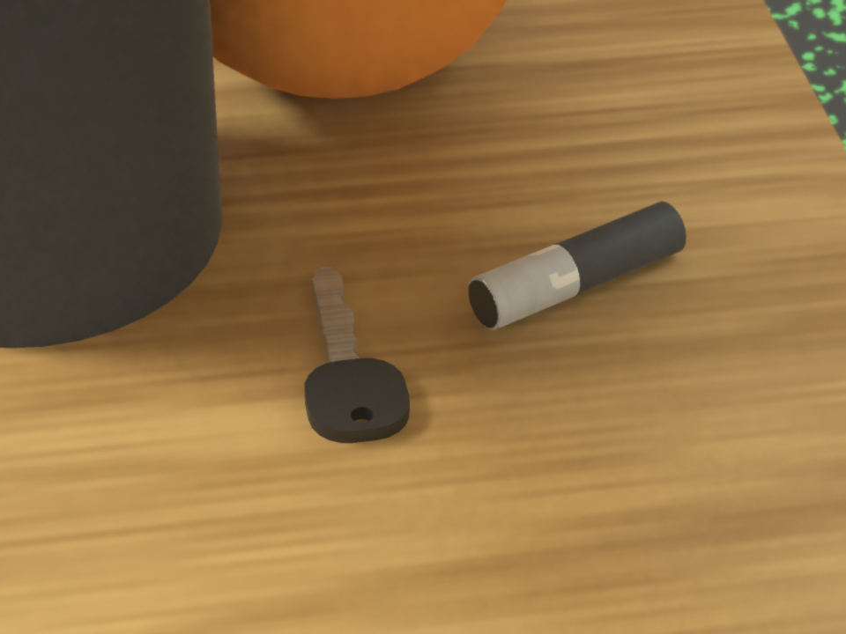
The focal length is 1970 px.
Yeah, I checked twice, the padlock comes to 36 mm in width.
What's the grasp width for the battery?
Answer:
10 mm
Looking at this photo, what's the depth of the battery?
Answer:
366 mm
